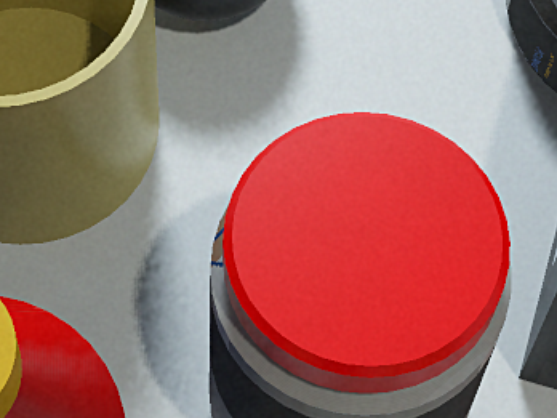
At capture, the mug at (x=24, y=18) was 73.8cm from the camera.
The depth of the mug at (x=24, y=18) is 73.8cm.
